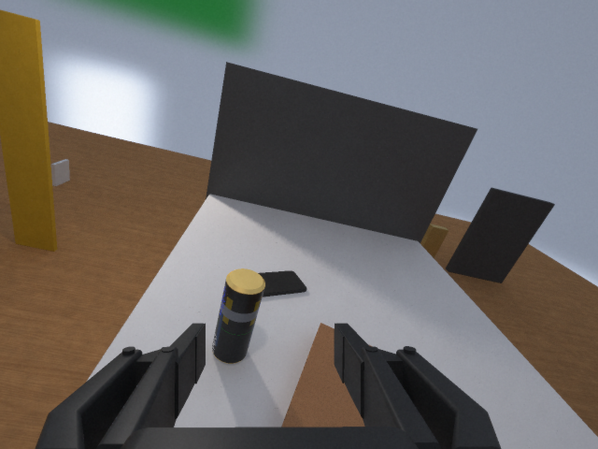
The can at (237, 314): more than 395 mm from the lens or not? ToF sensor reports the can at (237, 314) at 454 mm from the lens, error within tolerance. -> yes
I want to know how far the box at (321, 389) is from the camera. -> Depth: 470 mm.
